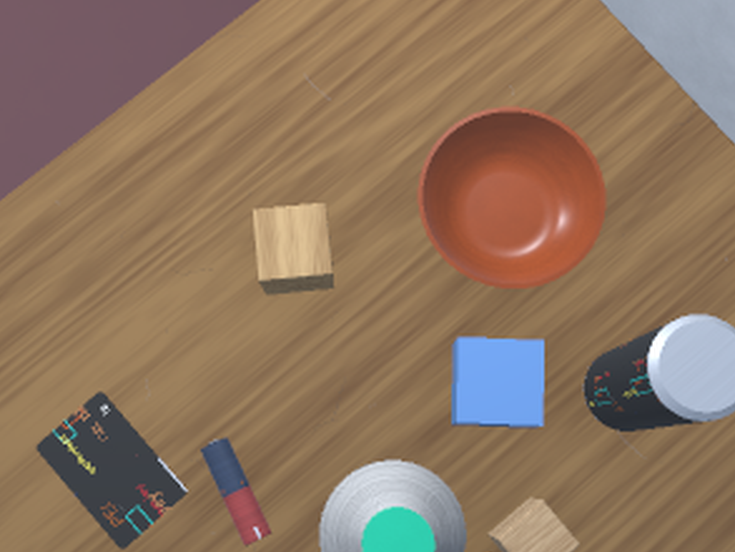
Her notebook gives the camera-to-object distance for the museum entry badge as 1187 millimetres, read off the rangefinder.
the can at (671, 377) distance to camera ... 432 millimetres.
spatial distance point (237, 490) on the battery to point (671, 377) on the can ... 260 millimetres.
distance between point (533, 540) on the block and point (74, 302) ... 323 millimetres.
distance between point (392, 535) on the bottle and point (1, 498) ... 306 millimetres.
